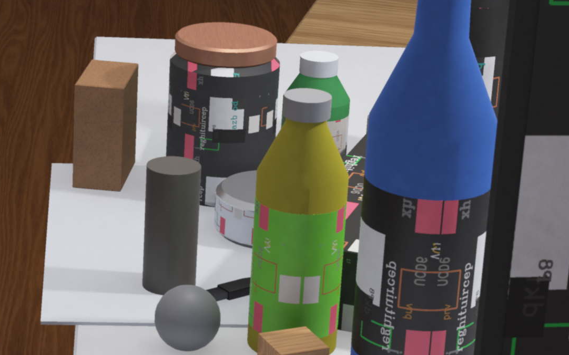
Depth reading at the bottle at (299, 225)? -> About 119 centimetres.
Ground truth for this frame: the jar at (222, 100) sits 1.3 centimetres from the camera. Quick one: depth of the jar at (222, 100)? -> It looks closer to 143.7 centimetres, so I'd double-check that 1.3 centimetres.
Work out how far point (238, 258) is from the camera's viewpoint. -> About 138 centimetres from the camera.
